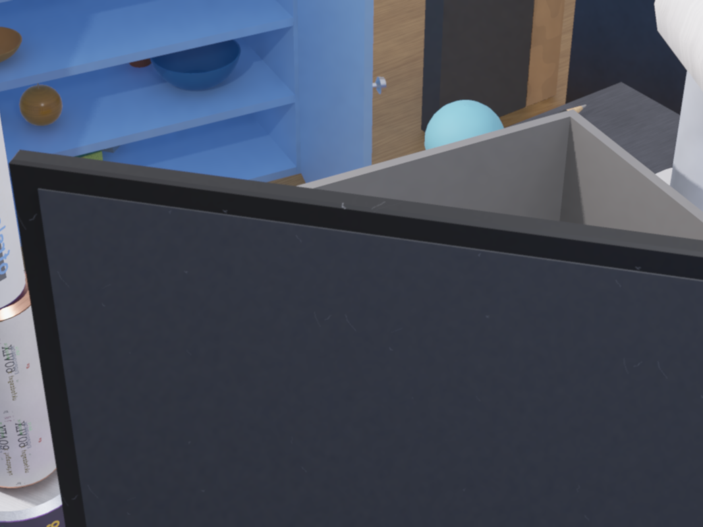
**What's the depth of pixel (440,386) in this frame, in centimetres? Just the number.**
47.6

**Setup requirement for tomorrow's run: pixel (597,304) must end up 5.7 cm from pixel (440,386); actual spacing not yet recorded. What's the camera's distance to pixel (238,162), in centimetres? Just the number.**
293

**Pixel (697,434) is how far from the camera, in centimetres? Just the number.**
46.3

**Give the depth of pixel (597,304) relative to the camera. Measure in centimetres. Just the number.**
44.3

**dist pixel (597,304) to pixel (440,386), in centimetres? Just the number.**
6.2

